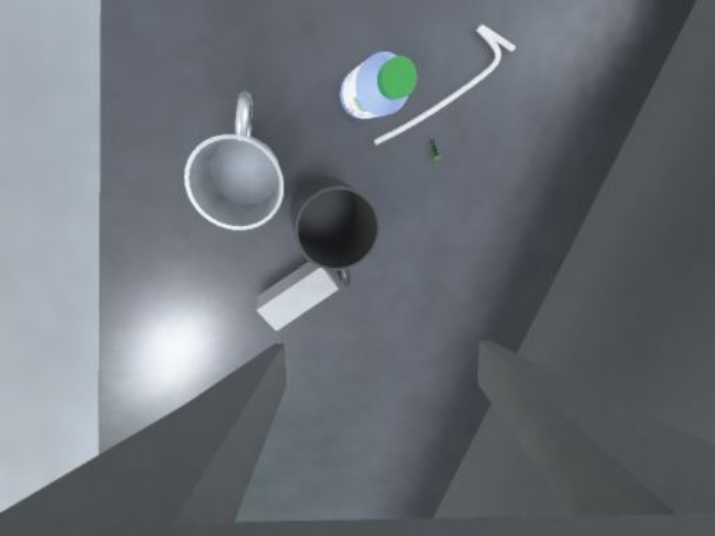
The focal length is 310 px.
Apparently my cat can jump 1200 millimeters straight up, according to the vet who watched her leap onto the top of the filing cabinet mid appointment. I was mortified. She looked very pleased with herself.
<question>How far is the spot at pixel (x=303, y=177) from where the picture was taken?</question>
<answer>372 millimeters</answer>
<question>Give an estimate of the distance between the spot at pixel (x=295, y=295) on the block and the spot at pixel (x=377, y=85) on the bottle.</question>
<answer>243 millimeters</answer>
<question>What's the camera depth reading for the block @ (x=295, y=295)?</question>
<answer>385 millimeters</answer>
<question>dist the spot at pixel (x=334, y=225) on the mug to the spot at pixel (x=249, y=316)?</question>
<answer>169 millimeters</answer>
